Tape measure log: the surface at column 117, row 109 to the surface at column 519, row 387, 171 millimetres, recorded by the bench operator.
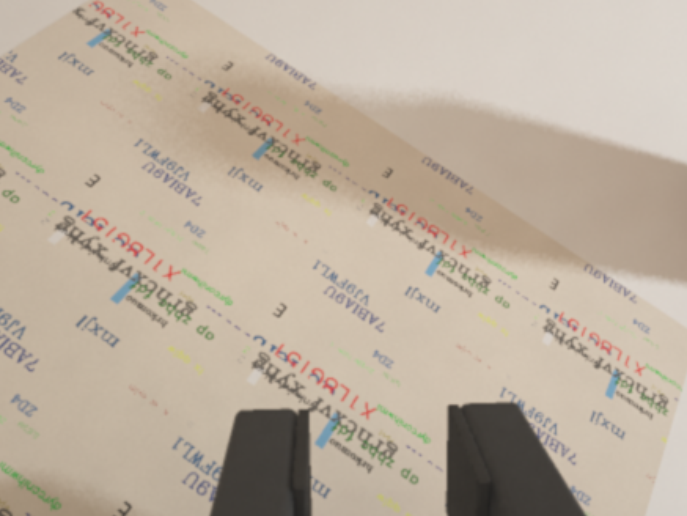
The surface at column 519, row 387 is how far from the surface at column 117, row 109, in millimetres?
171mm
